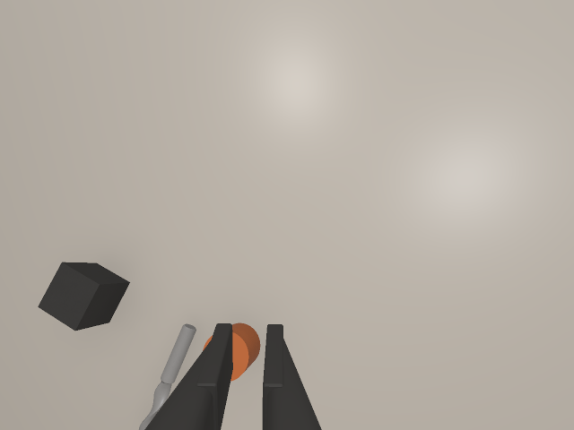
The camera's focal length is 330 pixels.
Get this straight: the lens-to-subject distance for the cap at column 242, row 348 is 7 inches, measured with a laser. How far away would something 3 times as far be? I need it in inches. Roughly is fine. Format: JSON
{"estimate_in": 21}

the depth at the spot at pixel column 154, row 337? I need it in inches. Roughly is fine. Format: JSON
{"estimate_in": 8}

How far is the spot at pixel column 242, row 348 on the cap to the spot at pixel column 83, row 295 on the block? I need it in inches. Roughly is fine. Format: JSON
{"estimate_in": 4}

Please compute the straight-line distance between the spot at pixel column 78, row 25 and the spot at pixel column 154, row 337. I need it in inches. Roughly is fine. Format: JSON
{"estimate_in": 10}

